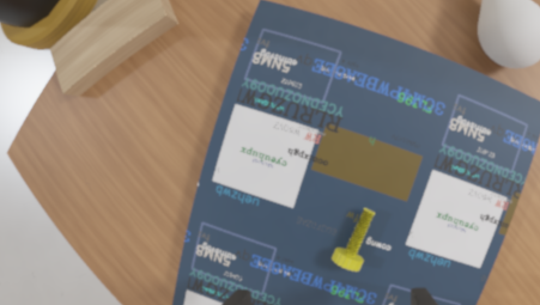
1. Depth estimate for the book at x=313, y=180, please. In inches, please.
Roughly 7 inches from the viewpoint.
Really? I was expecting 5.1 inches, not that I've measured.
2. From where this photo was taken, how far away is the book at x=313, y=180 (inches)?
It's 7 inches away.
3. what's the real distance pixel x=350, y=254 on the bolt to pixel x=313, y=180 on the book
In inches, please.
Around 1.6 inches, point to point.
